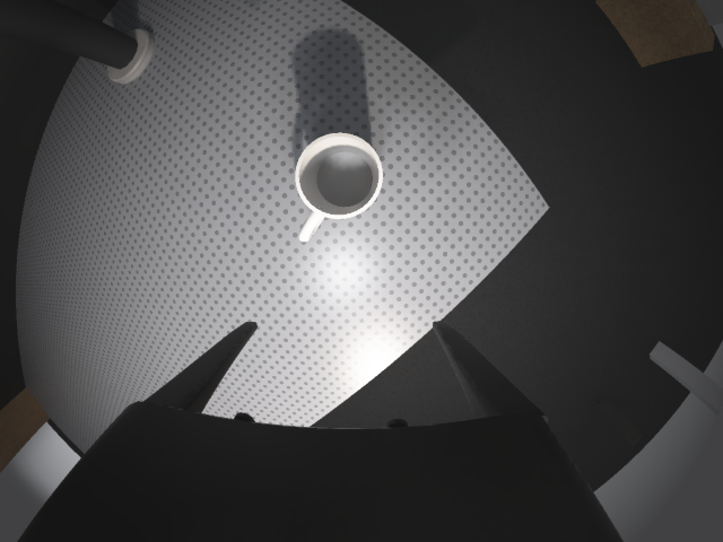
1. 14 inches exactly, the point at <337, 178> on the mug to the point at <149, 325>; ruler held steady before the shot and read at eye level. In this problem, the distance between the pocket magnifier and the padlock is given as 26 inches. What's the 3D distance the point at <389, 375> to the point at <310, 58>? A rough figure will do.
43 inches.
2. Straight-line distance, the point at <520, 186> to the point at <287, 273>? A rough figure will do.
12 inches.
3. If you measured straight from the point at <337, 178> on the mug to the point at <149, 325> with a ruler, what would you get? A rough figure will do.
14 inches.
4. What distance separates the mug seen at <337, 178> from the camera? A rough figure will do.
11 inches.
